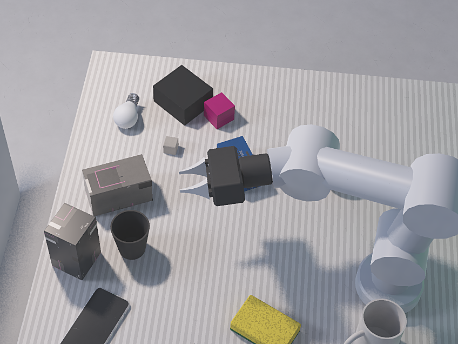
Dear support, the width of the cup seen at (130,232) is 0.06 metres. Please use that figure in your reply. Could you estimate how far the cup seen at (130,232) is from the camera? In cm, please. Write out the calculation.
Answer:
Actual span ≈ 6.0 cm (given)
Edge pixels: (112, 234), (148, 234)
Span in pixels = 148 - 112 = 36 px
Focal length ≈ 920 px
Distance = focal length × actual span / span in pixels = 920 × 6.0 / 36 = 153.3 cm
